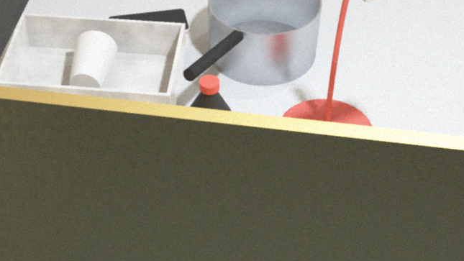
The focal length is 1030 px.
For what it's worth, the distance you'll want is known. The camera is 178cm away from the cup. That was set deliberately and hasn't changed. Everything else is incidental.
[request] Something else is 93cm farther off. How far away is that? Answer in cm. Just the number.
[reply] 271
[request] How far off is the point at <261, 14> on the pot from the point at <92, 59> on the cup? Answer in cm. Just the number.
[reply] 37
